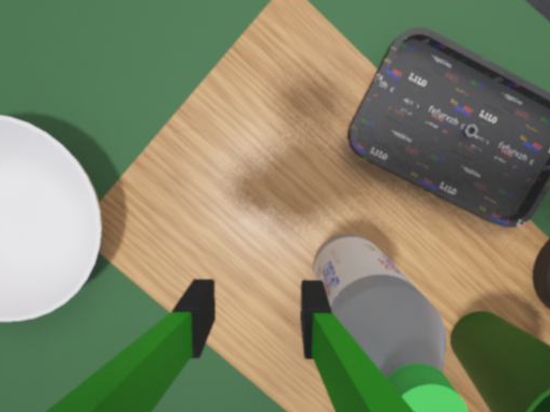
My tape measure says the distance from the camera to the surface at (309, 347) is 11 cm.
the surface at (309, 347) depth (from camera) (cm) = 11
